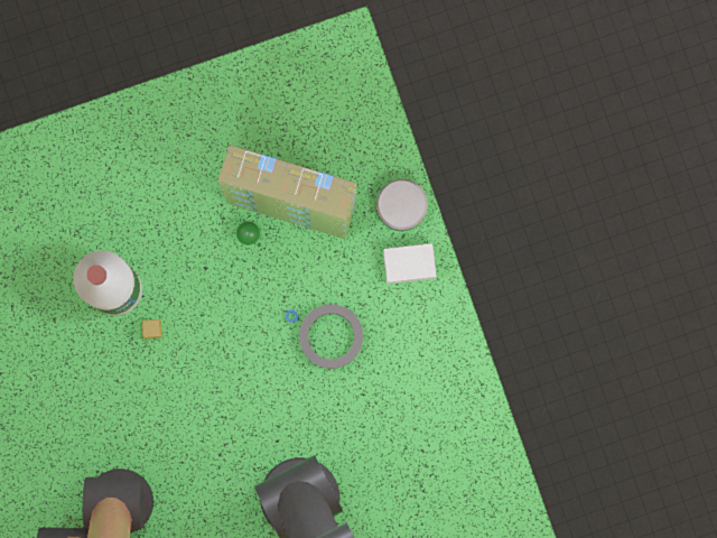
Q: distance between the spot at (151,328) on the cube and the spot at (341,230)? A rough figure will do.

About 0.4 metres, straight-line.

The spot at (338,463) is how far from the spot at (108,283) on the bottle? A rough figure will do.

About 0.5 metres, straight-line.

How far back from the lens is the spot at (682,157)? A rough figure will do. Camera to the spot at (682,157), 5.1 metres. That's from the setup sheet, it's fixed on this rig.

That's given as 5.1 metres.

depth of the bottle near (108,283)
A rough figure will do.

Depth: 3.8 metres.

